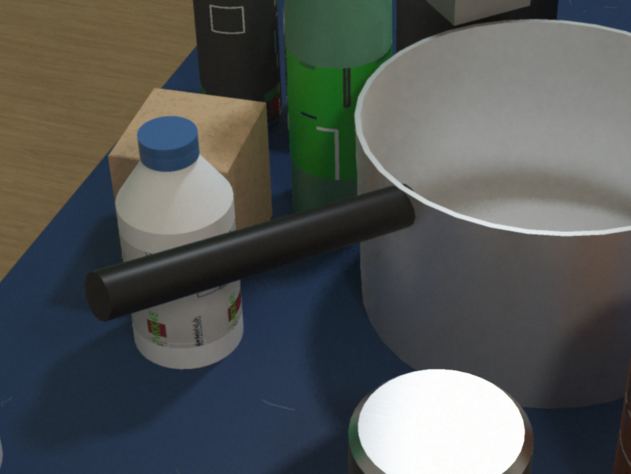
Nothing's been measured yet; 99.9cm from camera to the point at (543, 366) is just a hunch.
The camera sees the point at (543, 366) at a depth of 69.9cm.
